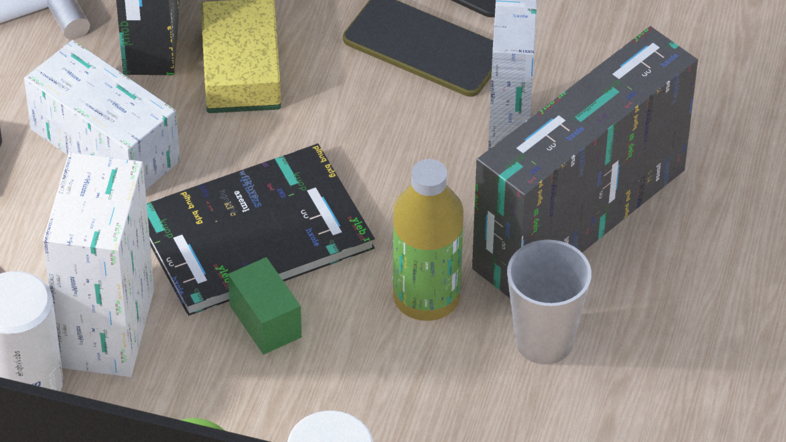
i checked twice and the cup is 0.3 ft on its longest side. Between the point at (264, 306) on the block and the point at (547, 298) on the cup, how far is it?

0.7 ft.

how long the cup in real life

0.3 ft.

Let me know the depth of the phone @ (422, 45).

8 ft.

